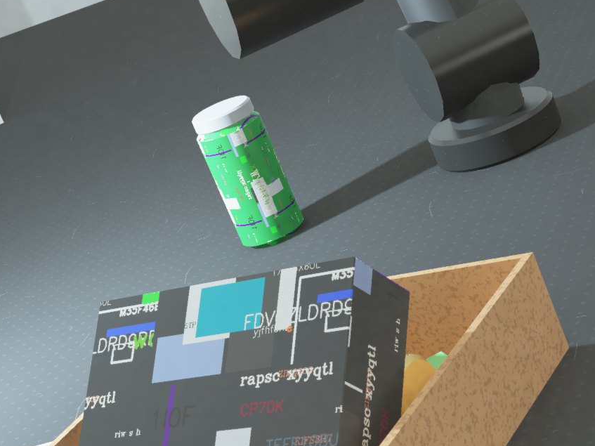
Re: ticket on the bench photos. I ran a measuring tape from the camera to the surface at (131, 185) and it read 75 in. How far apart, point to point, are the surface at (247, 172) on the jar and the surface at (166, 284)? It comes to 5.4 in.
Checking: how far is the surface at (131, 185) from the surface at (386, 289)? Straight line: 40.3 in.
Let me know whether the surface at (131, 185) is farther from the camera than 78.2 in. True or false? False
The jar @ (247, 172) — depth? The camera is 56.5 in from the jar @ (247, 172).
